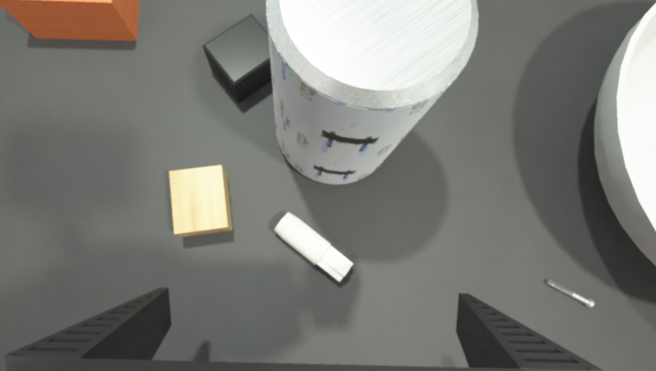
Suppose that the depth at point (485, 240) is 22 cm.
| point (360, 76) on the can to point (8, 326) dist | 19 cm |
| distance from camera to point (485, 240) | 22 cm |
